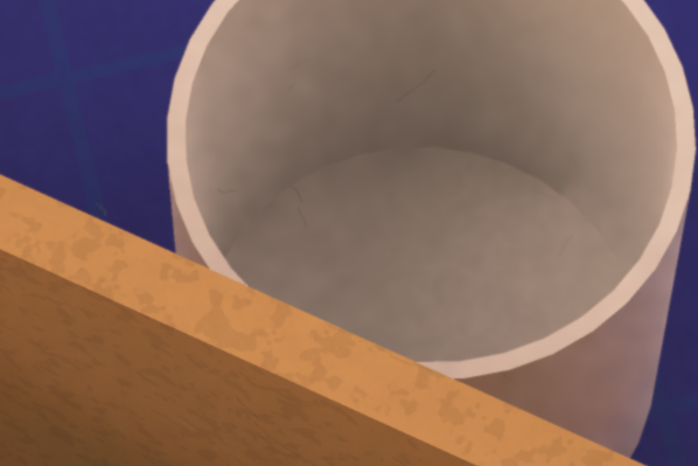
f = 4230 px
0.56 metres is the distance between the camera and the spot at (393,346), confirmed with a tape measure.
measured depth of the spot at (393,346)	0.56 metres
